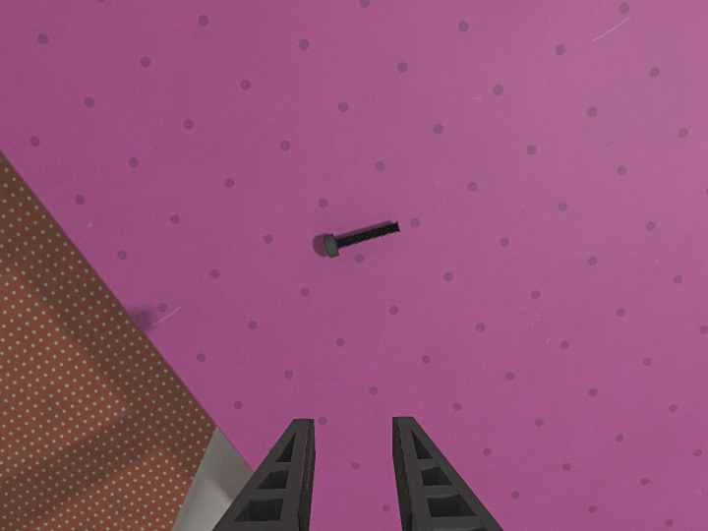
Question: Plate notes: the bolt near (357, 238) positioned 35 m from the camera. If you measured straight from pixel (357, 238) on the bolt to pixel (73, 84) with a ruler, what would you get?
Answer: 20 cm

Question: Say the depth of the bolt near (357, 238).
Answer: 35 m can't be right. It looks like about 35.1 cm.

